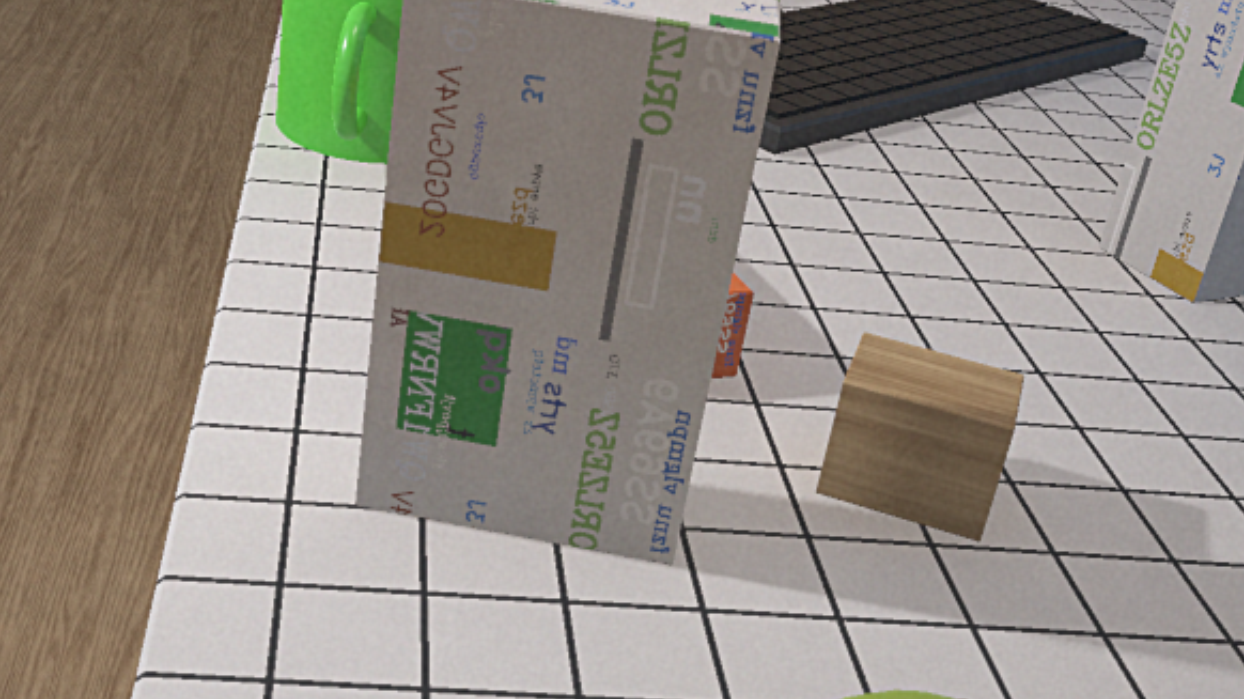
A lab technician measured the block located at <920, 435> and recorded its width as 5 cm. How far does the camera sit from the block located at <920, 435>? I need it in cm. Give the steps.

Physical size ≈ 5.0 cm (from the question)
Endpoints: (837, 411), (1003, 459)
Size in the image = sqrt((1003 - 837)^2 + (459 - 411)^2) = 173 px
Focal length ≈ 1600 px
Depth = focal length * physical size / size in the image = 1600 * 5.0 / 173 = 46.2 cm
